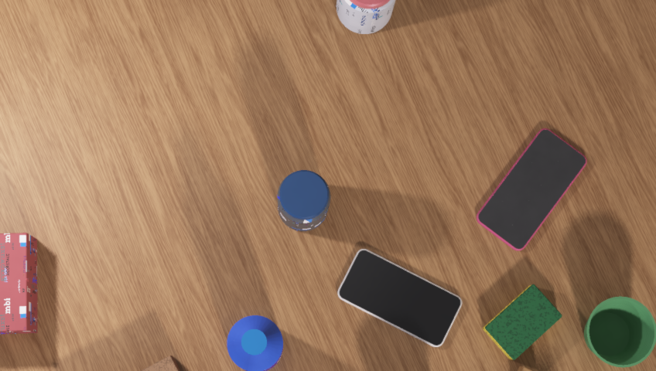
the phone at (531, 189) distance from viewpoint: 1.76 metres
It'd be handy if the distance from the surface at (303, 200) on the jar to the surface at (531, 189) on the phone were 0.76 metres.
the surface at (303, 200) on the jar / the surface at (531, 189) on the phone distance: 0.32 metres
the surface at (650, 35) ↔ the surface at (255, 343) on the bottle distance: 0.69 metres
